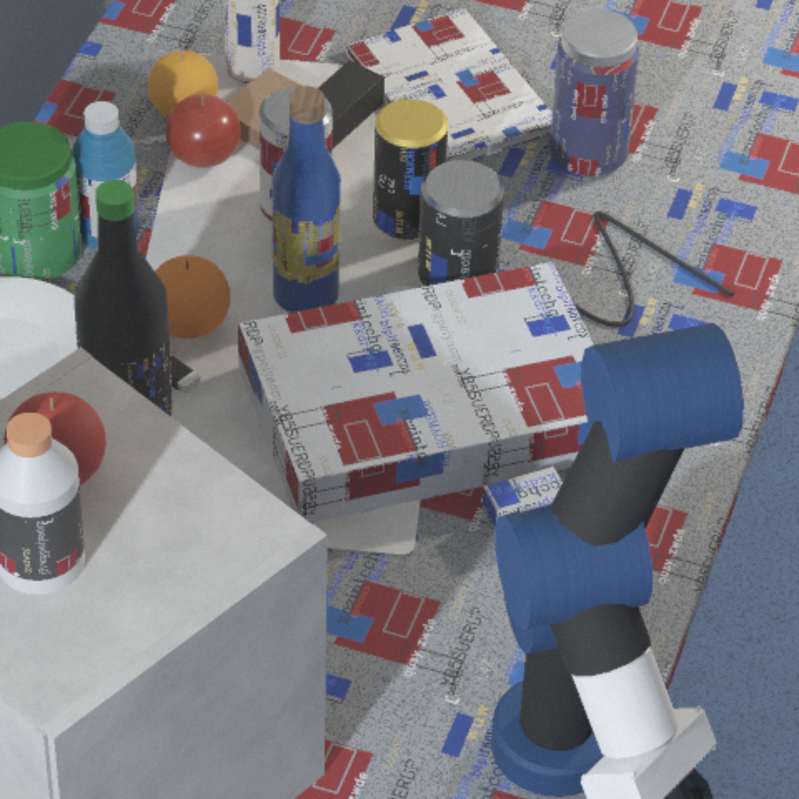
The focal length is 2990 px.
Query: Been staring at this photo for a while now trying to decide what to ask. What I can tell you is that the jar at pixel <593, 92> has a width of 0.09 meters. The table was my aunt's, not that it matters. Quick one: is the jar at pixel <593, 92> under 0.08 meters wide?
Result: no
